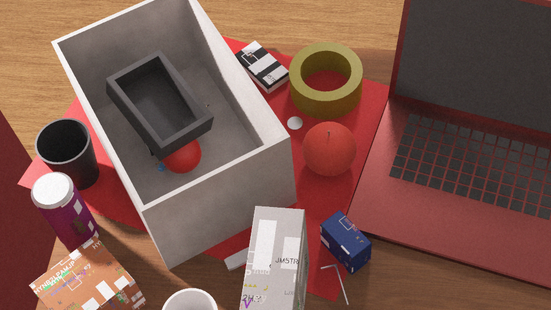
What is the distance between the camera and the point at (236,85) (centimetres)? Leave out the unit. 110.2
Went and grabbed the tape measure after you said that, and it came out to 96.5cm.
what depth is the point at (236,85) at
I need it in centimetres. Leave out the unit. 96.5
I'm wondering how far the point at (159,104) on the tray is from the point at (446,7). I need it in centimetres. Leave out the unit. 36.6
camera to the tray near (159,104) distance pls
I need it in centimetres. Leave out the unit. 99.2
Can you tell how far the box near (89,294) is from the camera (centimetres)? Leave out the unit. 87.1
